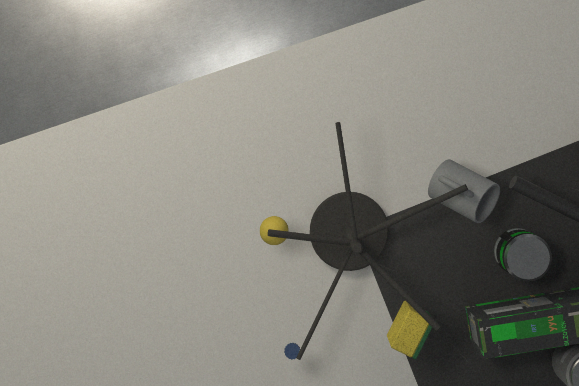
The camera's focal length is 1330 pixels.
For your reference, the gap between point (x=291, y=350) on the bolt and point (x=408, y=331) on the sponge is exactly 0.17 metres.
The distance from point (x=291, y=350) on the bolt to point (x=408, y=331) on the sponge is 0.17 metres.
